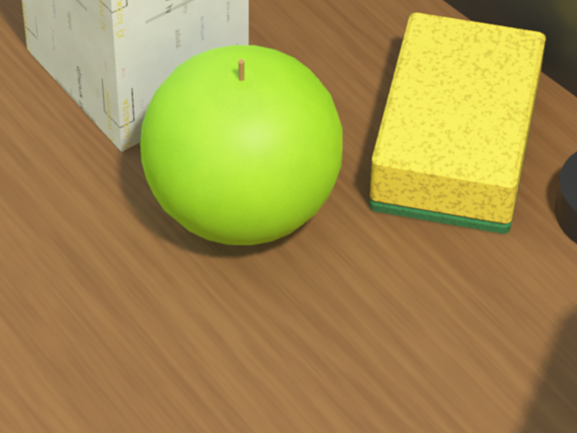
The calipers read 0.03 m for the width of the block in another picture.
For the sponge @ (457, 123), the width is 0.06 m.
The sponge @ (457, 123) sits 0.9 m from the camera.
